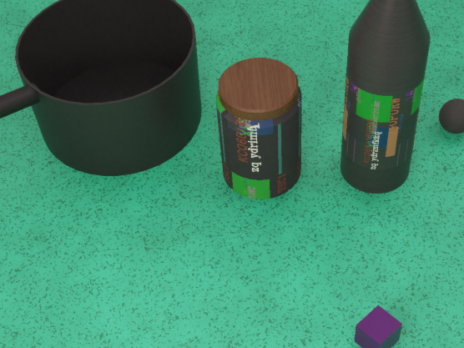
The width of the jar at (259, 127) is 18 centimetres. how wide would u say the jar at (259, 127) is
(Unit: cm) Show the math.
Physical span = 18.0 cm (from the question)
No estimate is needed, so the answer is 18.0 cm.
